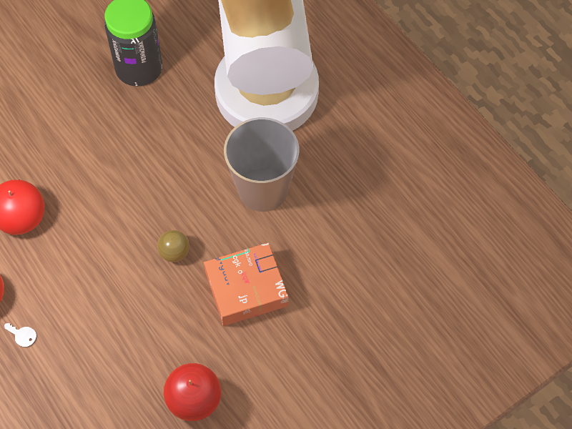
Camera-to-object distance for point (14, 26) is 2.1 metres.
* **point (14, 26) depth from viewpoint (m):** 2.1
